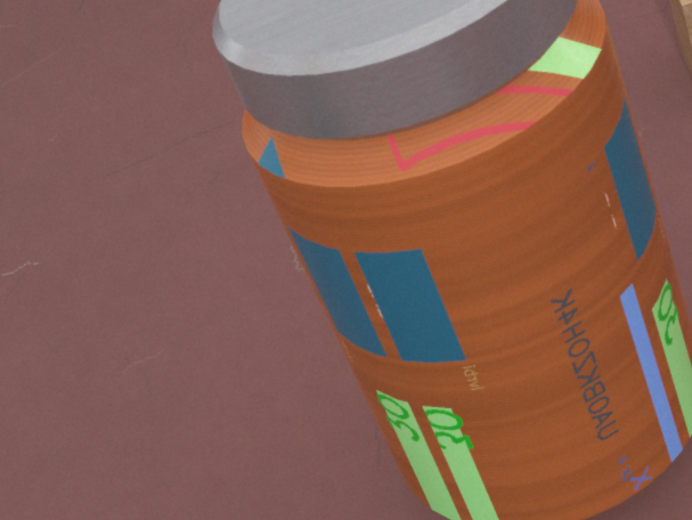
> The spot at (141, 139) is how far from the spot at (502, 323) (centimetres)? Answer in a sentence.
It comes to 22.2 centimetres.
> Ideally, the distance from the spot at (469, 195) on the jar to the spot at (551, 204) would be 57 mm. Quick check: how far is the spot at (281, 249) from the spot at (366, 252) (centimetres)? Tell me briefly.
approx 13.9 centimetres
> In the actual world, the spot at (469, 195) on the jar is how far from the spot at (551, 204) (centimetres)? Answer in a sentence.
It's about 1.4 centimetres.
